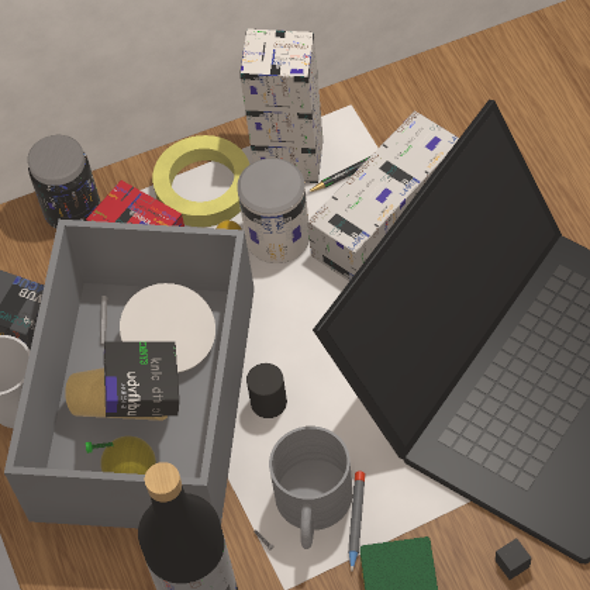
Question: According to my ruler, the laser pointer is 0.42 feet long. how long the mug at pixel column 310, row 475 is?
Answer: around 0.4 feet

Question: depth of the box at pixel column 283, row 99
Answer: around 5.9 feet

